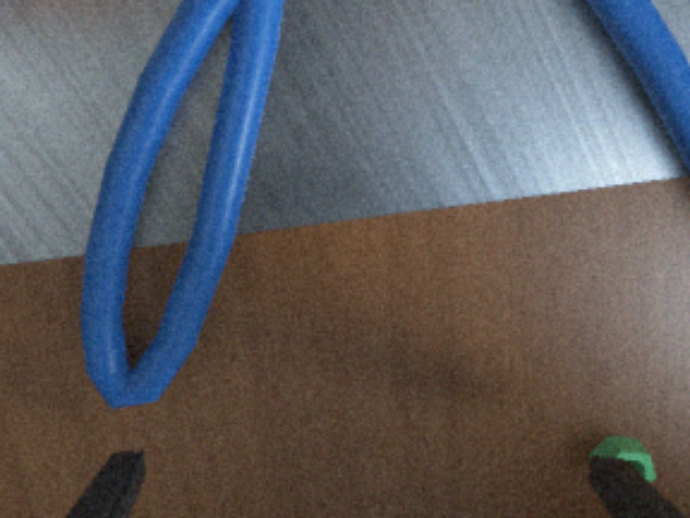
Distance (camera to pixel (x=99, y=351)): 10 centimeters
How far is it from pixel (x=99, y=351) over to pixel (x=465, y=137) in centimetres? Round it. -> 7 centimeters.
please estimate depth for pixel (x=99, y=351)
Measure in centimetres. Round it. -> 10 centimeters.
